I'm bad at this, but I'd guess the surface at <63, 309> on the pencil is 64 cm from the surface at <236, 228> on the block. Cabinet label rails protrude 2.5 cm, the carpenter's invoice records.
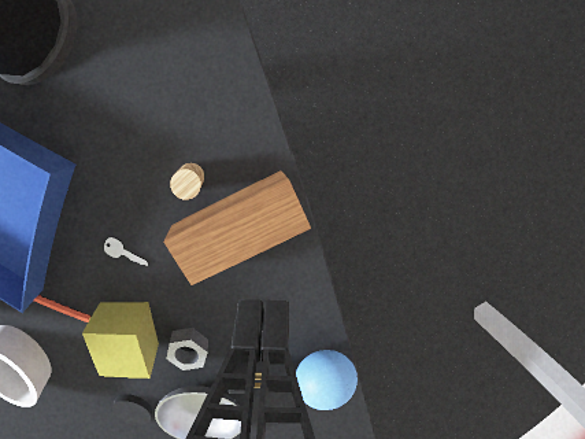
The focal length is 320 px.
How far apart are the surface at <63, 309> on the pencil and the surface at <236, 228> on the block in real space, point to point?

21.1 cm.

